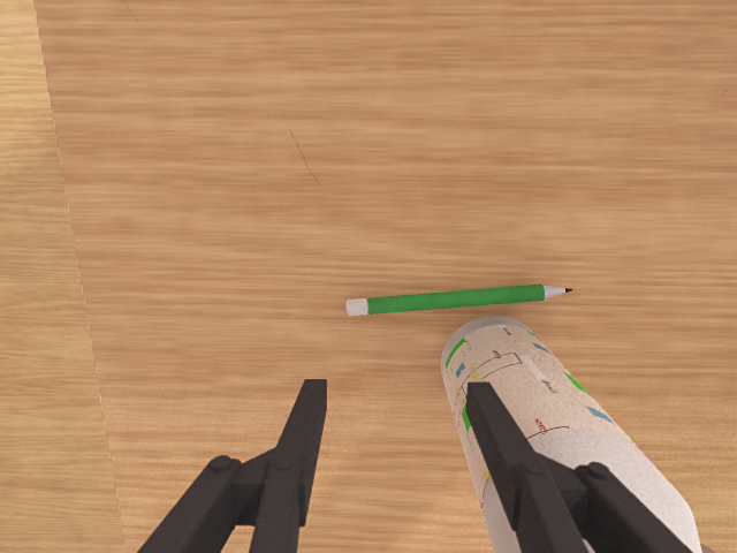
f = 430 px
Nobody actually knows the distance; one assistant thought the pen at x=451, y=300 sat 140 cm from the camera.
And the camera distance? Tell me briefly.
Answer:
Around 24.4 cm.
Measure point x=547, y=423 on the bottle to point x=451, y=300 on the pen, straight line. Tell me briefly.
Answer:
Estimated: 10.1 cm.
